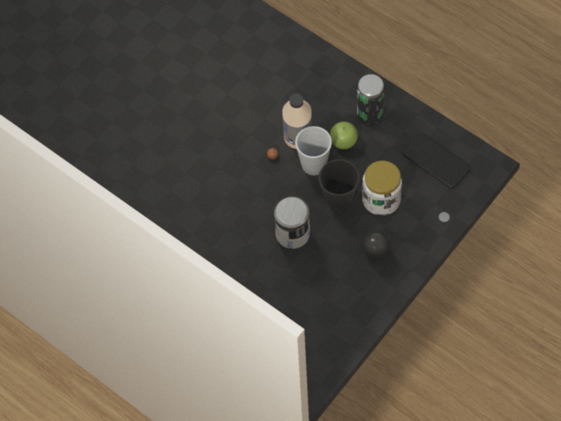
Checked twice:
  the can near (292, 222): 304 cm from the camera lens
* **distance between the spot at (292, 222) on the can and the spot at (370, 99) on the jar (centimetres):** 31
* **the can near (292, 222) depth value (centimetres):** 304
